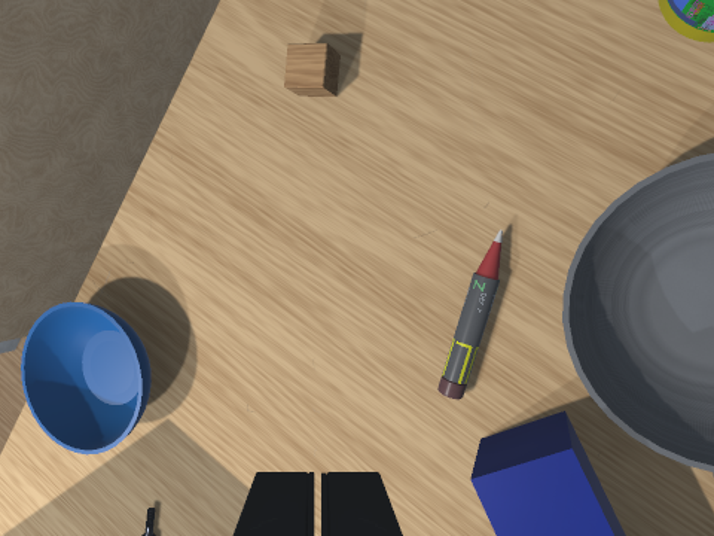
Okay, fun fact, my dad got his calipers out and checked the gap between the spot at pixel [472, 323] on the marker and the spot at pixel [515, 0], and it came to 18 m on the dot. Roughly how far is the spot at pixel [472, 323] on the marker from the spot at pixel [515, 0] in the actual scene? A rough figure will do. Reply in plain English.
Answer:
About 18cm, going by the photo. Is 18 m a typo?
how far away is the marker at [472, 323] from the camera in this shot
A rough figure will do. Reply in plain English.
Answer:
It's about 33cm away.
